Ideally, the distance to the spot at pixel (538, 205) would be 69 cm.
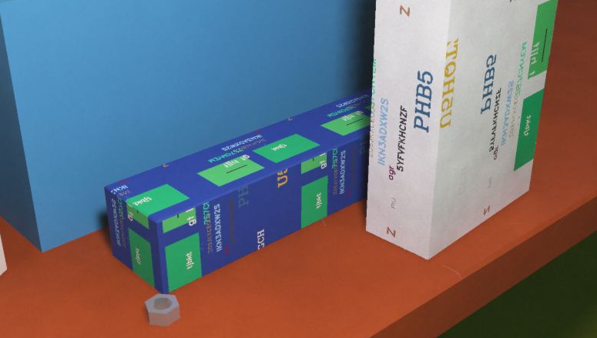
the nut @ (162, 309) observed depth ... 33.2 cm
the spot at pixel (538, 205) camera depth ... 42.2 cm
